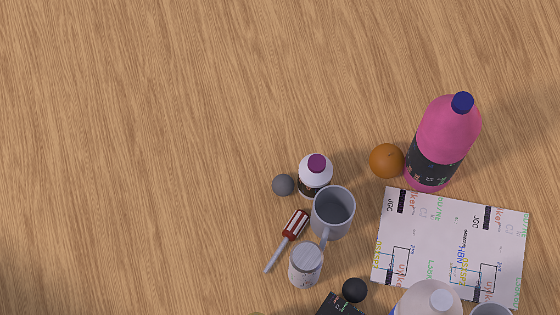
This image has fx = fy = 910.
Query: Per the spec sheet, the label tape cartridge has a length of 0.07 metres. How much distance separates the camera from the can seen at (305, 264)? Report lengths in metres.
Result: Its depth is about 1.4 metres.
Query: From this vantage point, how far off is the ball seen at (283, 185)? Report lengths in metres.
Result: 1.5 metres from the camera.
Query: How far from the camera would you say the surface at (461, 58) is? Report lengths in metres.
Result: 1.7 metres, roughly.
